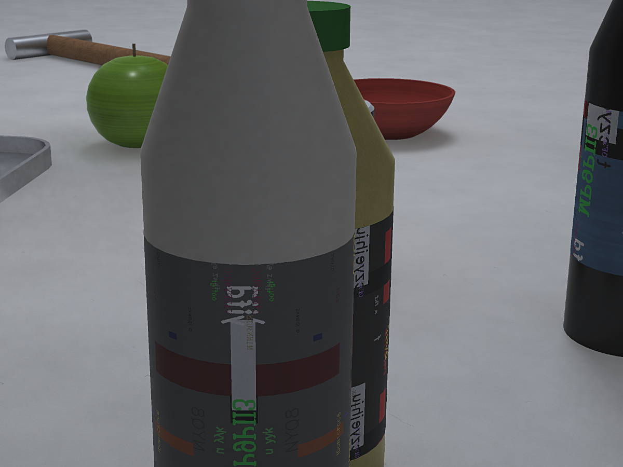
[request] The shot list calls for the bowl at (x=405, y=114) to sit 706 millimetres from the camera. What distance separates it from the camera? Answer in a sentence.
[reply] Relative to the camera, the bowl at (x=405, y=114) sits at a depth of 852 millimetres.
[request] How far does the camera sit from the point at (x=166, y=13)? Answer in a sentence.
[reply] Measured from the camera, the point at (x=166, y=13) is 1717 millimetres away.
